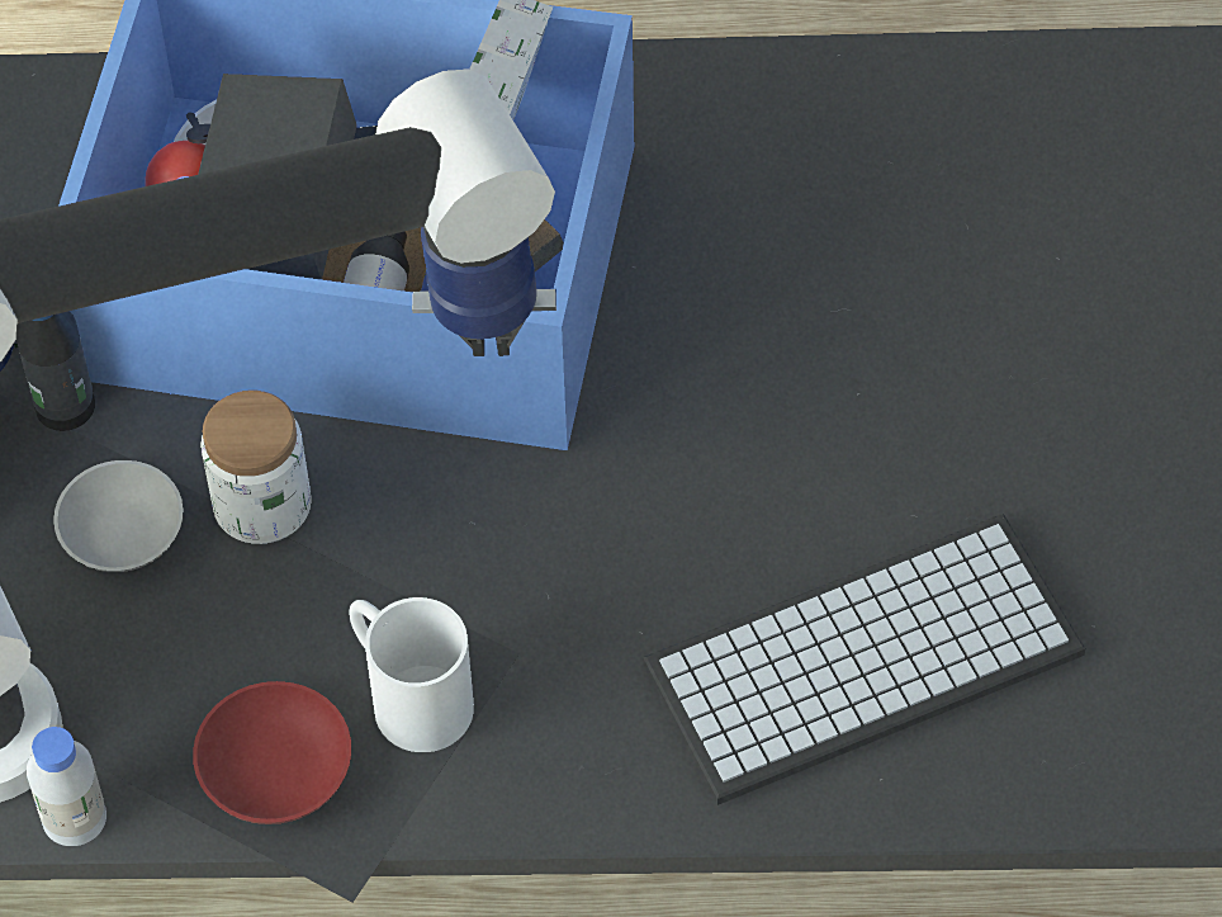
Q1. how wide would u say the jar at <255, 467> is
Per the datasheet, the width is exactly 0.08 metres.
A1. 0.08 metres

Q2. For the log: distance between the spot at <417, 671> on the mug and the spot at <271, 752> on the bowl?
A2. about 0.14 metres

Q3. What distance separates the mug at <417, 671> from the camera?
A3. about 2.96 metres

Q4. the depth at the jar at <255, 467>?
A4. about 2.94 metres

